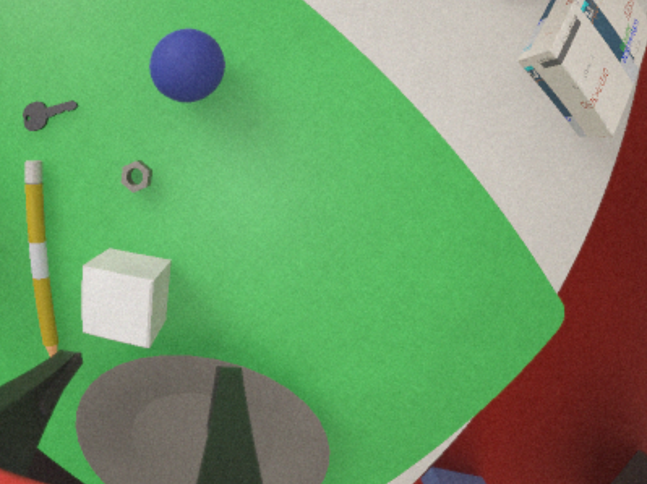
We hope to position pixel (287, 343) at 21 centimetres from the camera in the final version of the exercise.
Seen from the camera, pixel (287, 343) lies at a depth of 24 centimetres.
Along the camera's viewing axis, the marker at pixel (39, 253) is 19 centimetres out.
